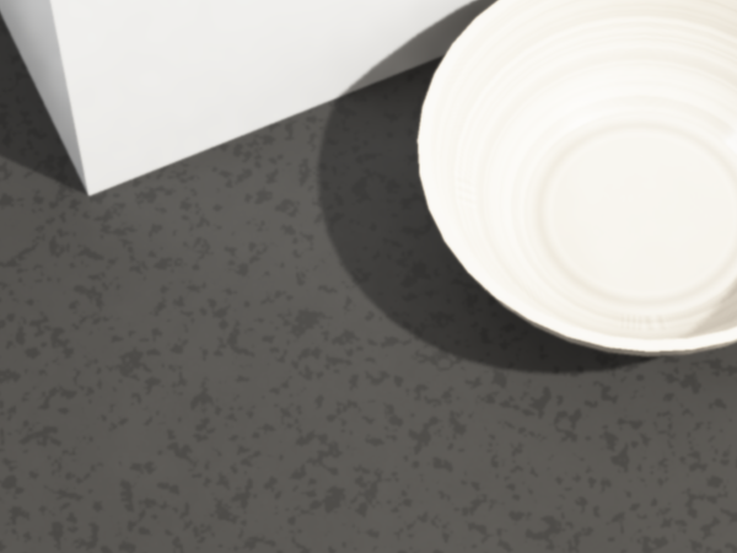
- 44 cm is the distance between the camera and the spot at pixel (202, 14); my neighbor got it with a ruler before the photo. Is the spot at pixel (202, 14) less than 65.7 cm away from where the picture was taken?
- Yes
